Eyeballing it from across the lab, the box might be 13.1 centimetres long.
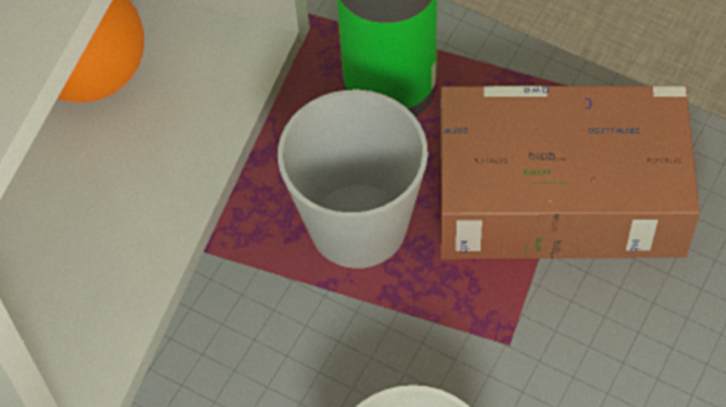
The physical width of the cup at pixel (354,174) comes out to 8.9 centimetres.
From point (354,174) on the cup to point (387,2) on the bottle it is 13.4 centimetres.
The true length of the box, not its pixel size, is 15.9 centimetres.
